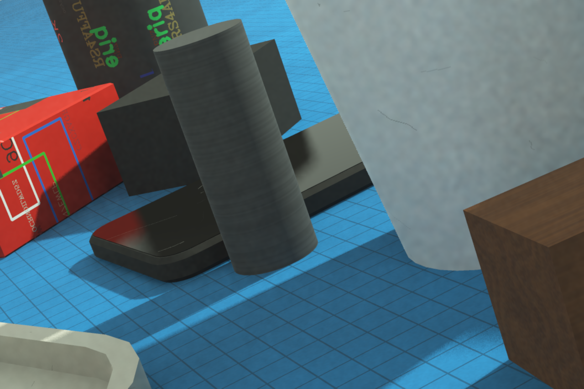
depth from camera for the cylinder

Maybe 309 millimetres.

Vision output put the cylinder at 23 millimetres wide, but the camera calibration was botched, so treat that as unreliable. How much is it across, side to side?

That'd be about 24 millimetres.

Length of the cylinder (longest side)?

close to 68 millimetres

